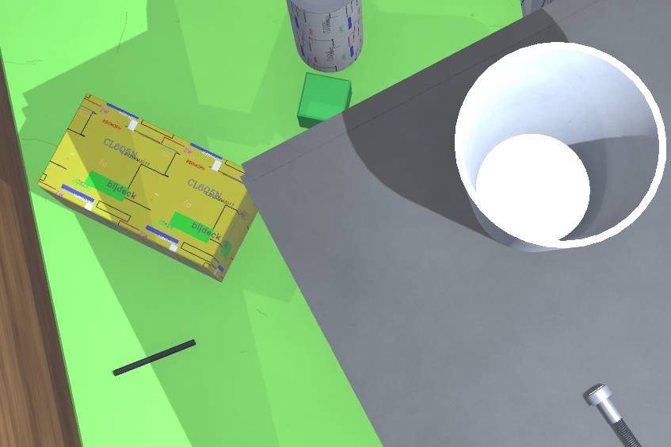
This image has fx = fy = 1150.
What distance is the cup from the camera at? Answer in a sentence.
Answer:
The camera is 0.586 meters from the cup.
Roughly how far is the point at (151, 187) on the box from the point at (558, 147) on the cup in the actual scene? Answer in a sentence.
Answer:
That's roughly 0.337 meters.
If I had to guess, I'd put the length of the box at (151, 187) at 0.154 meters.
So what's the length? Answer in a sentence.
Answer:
I make the box at (151, 187) about 0.148 meters.
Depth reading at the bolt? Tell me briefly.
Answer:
Somewhere near 0.559 meters.
